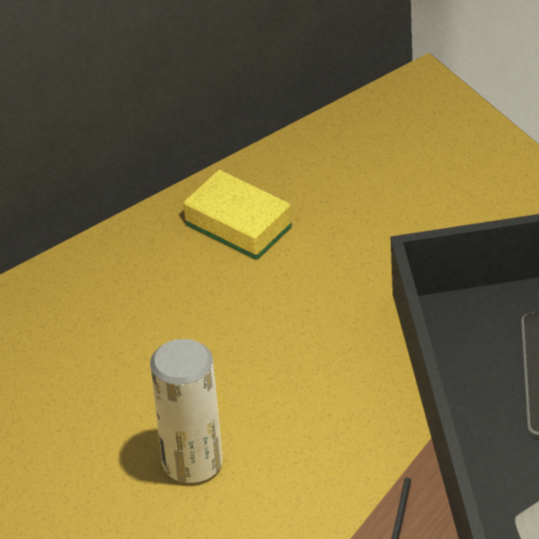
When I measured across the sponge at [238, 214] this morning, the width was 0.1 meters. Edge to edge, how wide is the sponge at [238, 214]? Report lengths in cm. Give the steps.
Real size = 10.0 cm (given)
So the width is 10.0 cm.
